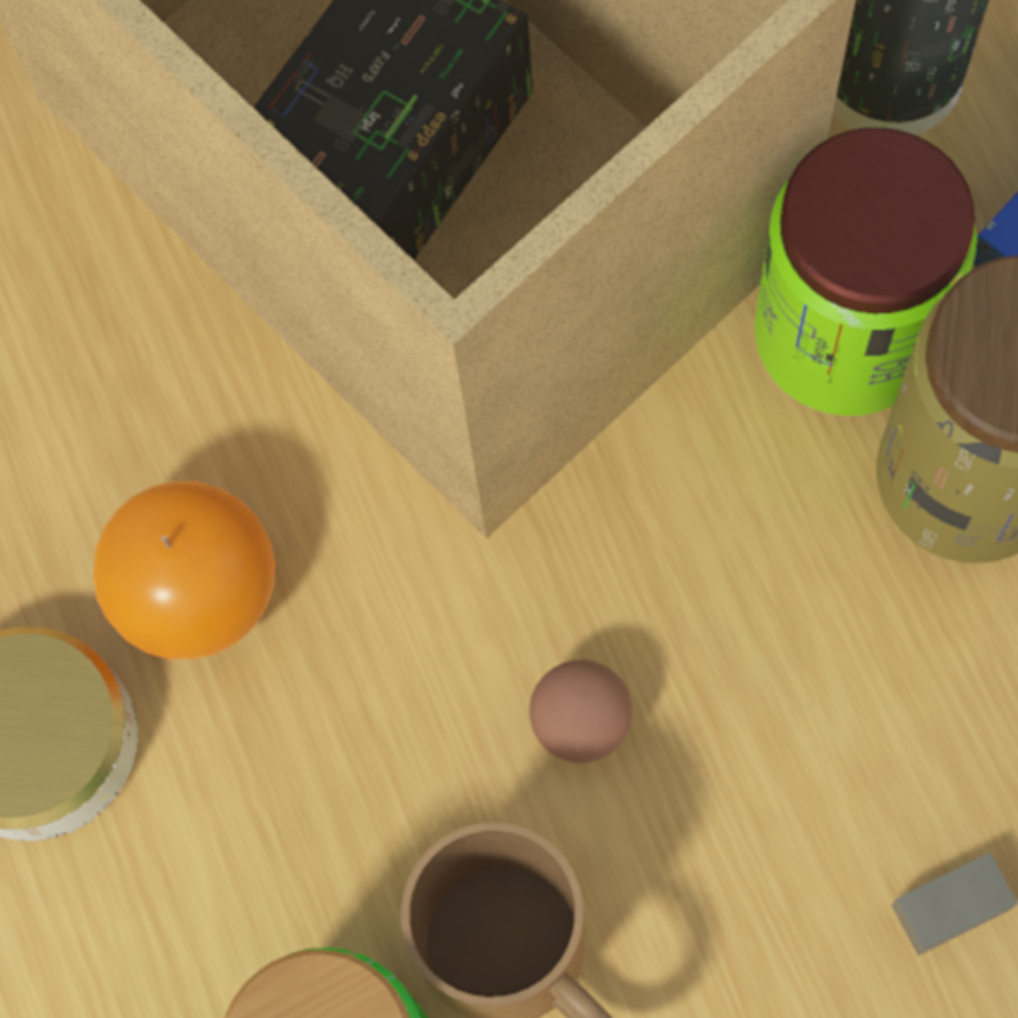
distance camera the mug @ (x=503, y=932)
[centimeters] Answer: 90.1 cm
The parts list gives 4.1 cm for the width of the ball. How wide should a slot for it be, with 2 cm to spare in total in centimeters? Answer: 6.1 cm
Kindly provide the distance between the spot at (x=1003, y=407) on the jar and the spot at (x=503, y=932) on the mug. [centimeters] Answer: 29.3 cm
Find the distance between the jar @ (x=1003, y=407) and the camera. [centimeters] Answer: 80.6 cm
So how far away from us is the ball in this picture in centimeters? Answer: 88.3 cm
